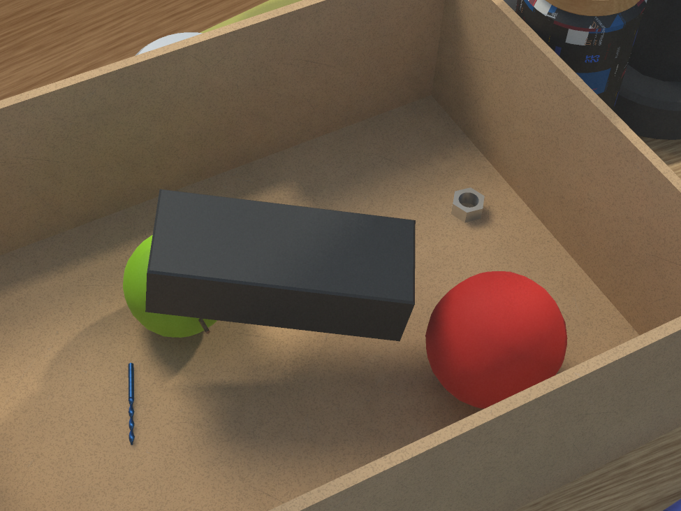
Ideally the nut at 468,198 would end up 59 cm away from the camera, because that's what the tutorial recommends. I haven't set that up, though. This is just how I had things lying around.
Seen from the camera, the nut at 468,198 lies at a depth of 79 cm.
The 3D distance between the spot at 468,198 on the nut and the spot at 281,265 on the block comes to 20 cm.
